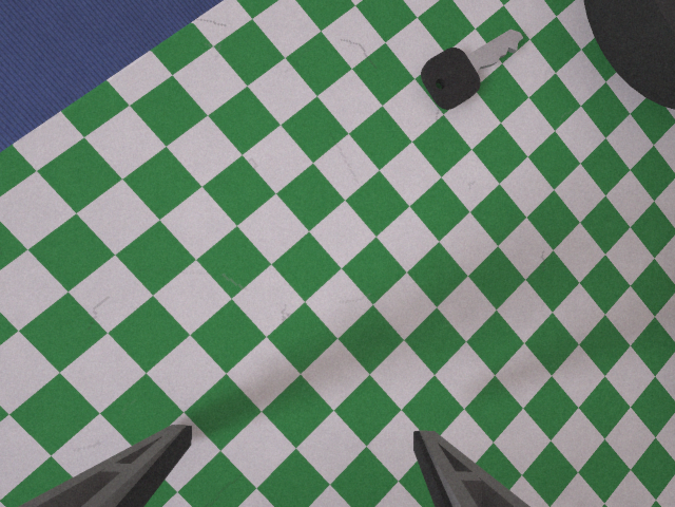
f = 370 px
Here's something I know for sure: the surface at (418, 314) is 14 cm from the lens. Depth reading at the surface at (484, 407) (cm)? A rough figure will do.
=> 14 cm
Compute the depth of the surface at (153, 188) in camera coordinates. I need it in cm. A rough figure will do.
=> 12 cm
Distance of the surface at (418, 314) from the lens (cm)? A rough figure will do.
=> 14 cm
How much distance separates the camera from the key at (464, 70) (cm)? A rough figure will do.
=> 15 cm
